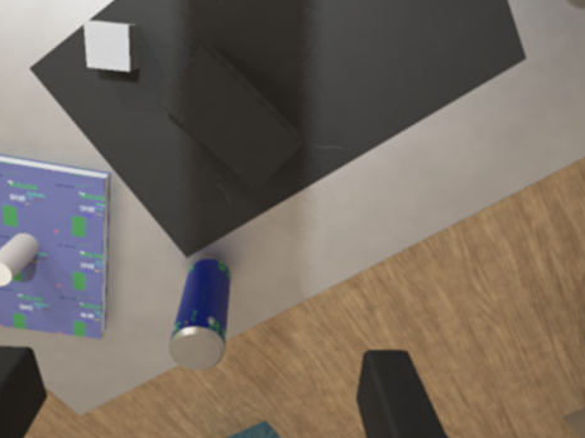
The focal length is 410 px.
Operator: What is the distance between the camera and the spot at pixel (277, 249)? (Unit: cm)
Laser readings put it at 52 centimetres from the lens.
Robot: 52 centimetres
